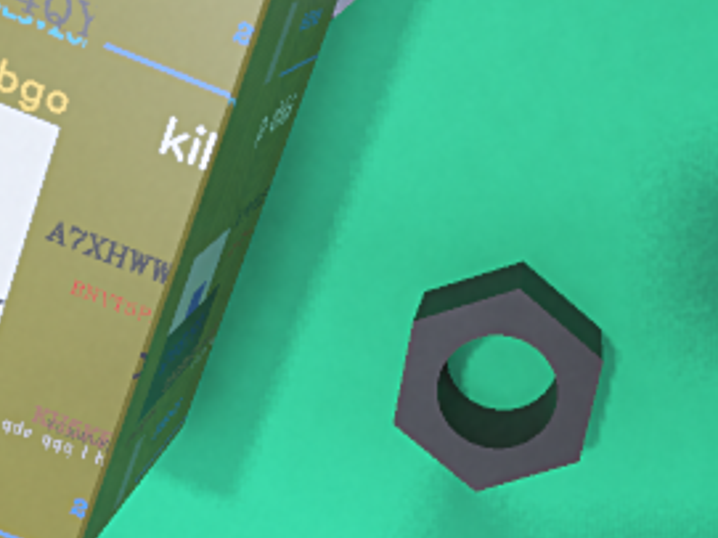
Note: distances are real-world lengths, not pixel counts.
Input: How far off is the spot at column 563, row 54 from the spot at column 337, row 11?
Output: 0.05 metres
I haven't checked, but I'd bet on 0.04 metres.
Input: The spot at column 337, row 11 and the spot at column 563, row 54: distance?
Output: 0.05 metres
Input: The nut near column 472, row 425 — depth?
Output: 0.25 metres
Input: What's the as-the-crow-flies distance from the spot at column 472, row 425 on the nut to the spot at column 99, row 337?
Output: 0.08 metres
